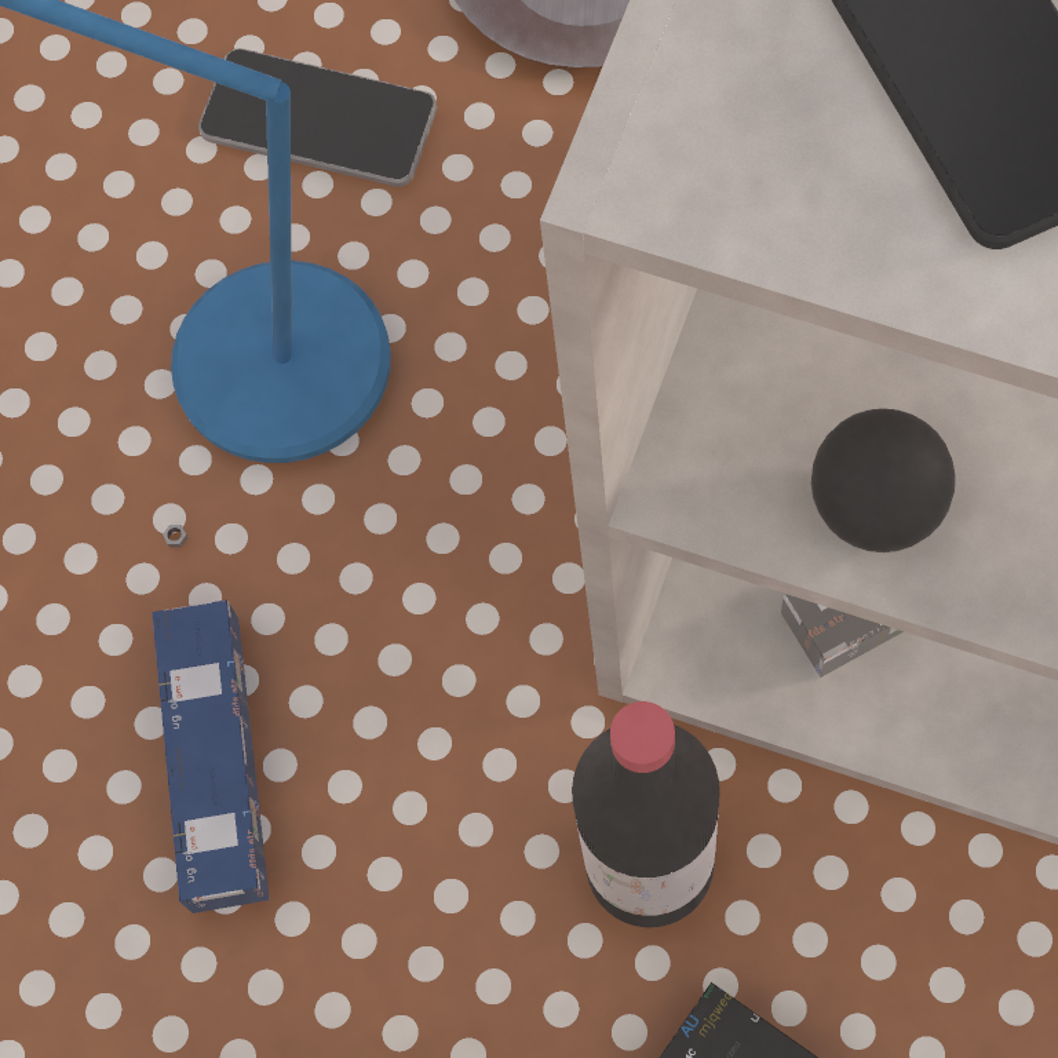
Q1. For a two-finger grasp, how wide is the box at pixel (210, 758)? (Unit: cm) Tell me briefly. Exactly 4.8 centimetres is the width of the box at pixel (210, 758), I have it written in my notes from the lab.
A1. 4.8 centimetres wide.

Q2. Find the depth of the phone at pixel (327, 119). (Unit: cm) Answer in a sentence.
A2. The camera is 139.8 centimetres from the phone at pixel (327, 119).

